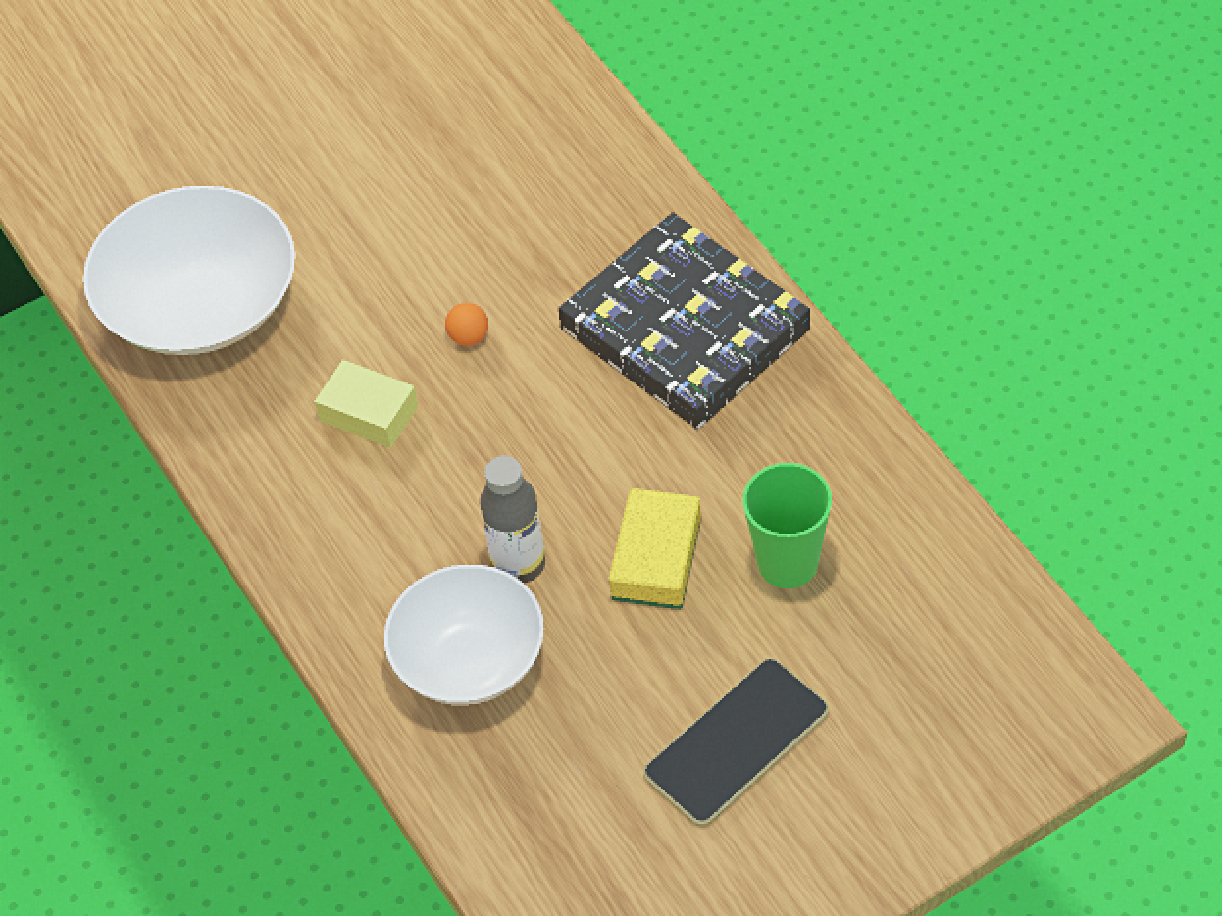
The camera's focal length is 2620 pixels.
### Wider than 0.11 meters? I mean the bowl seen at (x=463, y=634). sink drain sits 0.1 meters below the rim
yep

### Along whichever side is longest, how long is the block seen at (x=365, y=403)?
0.08 meters

